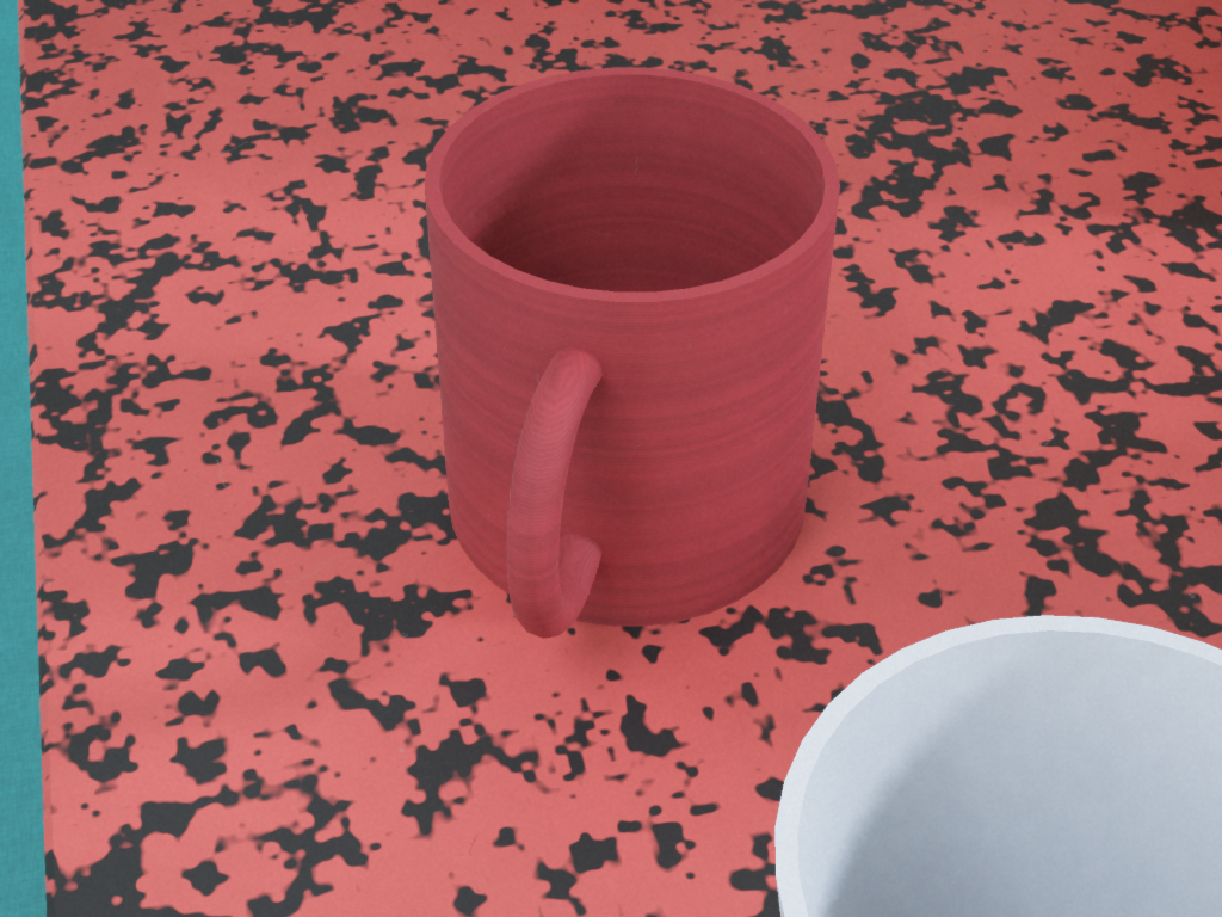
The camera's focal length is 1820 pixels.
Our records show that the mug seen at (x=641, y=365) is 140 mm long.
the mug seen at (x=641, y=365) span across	93 mm
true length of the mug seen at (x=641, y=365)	140 mm
